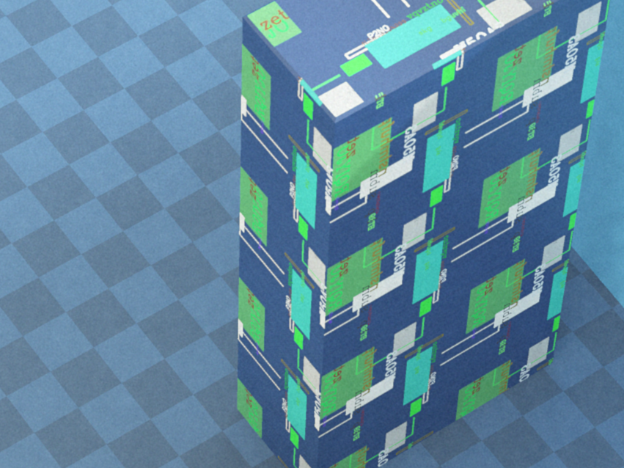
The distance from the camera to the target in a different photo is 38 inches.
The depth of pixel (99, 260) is 38 inches.
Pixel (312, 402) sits 34.6 inches from the camera.
